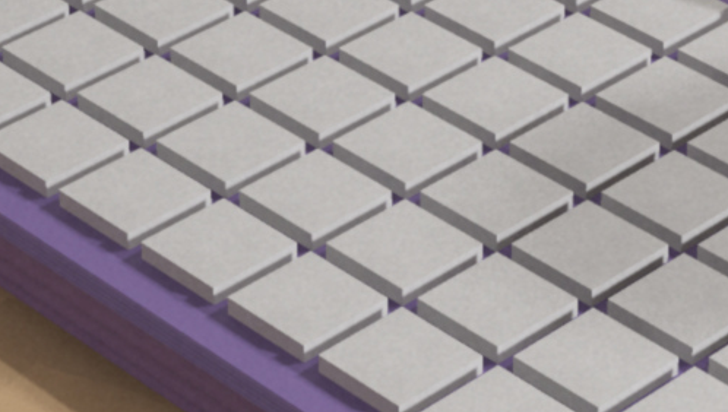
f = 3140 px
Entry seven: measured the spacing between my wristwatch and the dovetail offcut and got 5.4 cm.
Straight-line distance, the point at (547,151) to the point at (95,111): 7.1 cm.
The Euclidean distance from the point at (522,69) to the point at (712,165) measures 4 cm.
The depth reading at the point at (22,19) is 50.7 cm.
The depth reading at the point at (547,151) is 47.4 cm.
